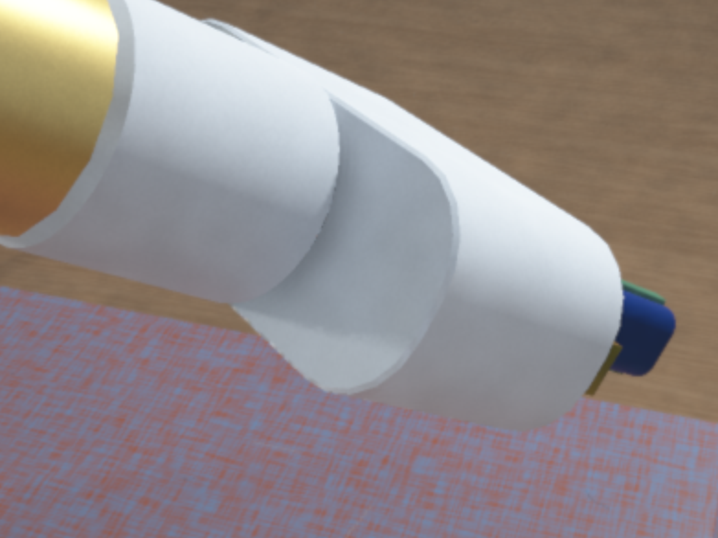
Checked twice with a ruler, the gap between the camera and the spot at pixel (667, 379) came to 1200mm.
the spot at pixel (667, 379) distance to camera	1200mm
